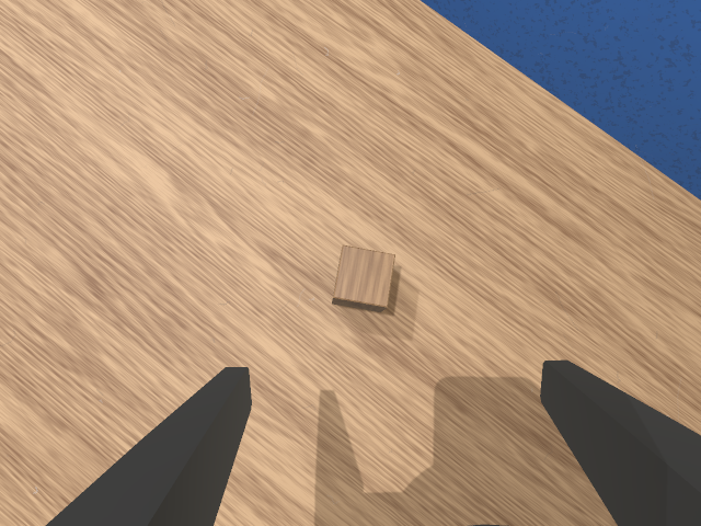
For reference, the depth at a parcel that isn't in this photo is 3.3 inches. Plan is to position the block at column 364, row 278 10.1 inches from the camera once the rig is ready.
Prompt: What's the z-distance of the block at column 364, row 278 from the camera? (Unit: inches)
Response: 8.4

